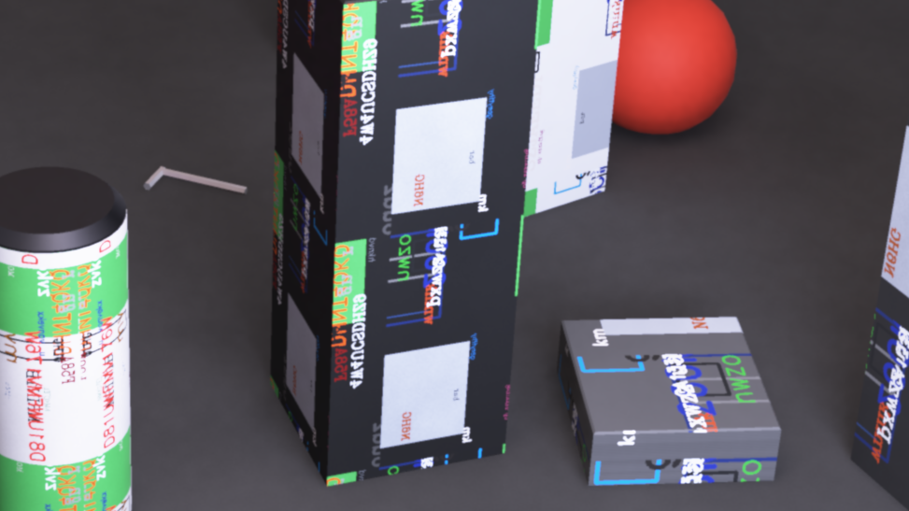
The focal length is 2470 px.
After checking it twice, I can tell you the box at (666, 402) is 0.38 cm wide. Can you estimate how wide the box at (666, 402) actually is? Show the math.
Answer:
0.38 cm can't be right, so I'll go by the picture.
Distance ≈ 95.2 cm
Edge pixels: (566, 403), (768, 397)
Apparent size = √((768 − 566)² + (403 − 397)²) = 202 px
Physical size = distance × apparent size / focal length = 95.2 × 202 / 2470 = 7.8 cm
